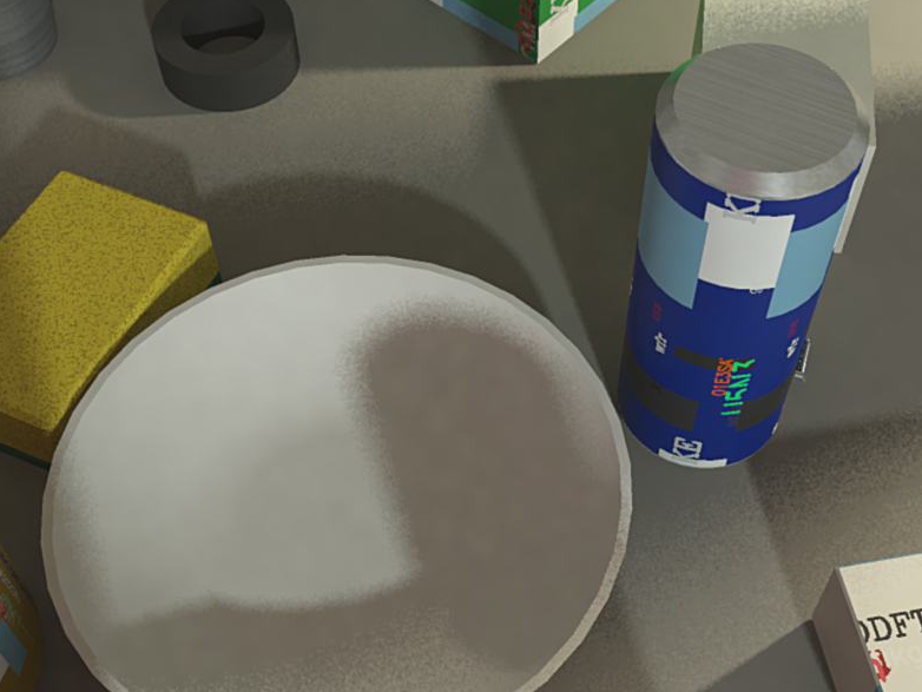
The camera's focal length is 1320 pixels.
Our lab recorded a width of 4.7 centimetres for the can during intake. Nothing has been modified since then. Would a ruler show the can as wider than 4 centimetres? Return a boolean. true
